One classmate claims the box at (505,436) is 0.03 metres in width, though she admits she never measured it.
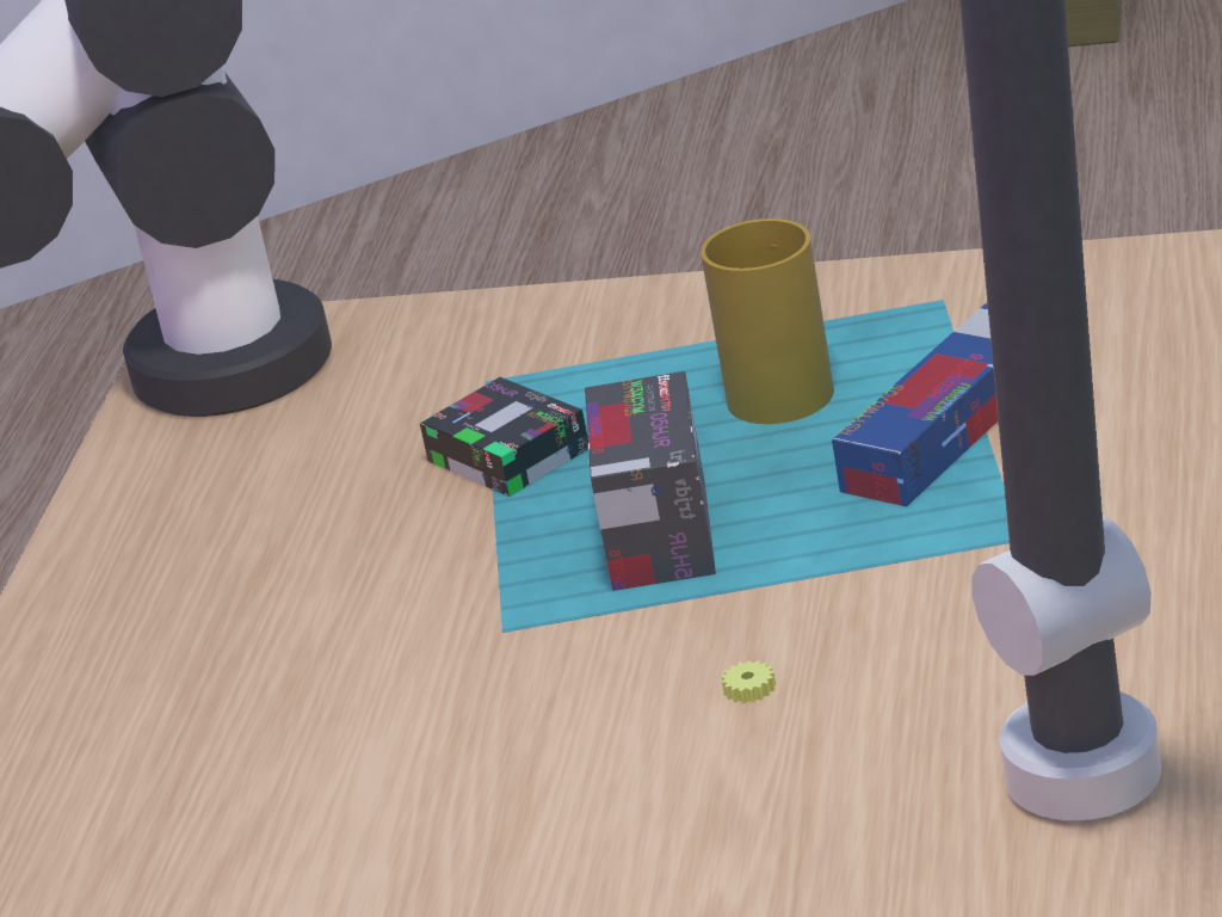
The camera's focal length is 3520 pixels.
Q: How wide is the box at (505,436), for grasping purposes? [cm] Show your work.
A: Depth ≈ 229.1 cm
Edge pixels: (447, 469), (563, 402)
Span in the image = √((563 - 447)² + (469 - 402)²) = 134 px
True span = depth · span in the image / focal length = 229.1 · 134 / 3520 = 8.7 cm
